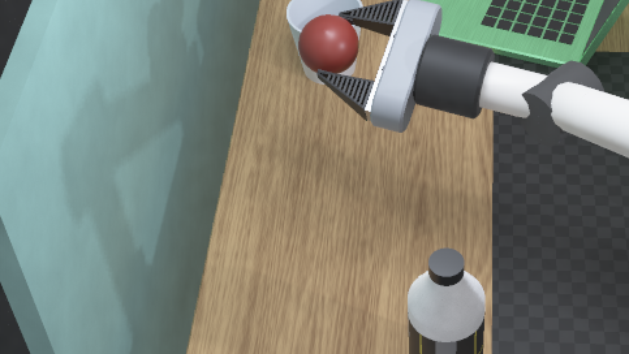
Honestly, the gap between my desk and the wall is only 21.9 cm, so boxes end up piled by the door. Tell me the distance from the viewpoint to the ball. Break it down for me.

Physical size ≈ 5.5 cm
Endpoints: (298, 44), (358, 44)
Size in pixels = 358 − 298 = 60 px
Focal length ≈ 1250 px
Distance from the camera = focal length × physical size / size in pixels = 1250 × 5.5 / 60 = 114.6 cm
